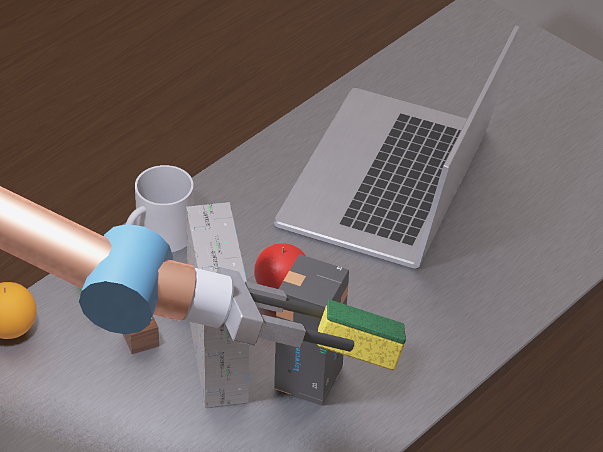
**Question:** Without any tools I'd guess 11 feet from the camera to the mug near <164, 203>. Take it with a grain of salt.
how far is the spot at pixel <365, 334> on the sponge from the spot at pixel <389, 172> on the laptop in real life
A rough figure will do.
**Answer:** That's roughly 2 feet.

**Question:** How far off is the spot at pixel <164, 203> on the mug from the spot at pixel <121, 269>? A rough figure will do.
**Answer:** About 2 feet apart.

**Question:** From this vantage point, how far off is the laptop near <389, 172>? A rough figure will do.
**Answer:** Roughly 9 feet.

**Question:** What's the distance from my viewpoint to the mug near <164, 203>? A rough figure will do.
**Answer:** Somewhere near 8 feet.

